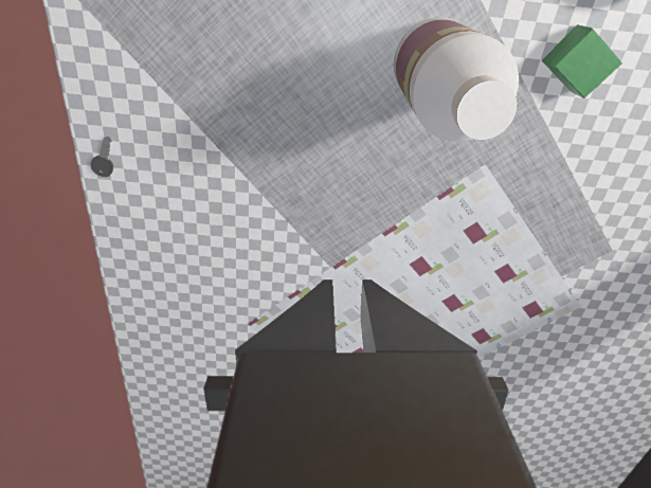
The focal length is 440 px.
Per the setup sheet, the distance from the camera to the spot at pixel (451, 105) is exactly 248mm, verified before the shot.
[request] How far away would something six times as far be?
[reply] 1488mm
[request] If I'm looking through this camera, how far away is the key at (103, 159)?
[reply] 397mm
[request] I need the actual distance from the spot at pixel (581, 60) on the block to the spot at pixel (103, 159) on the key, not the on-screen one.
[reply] 400mm
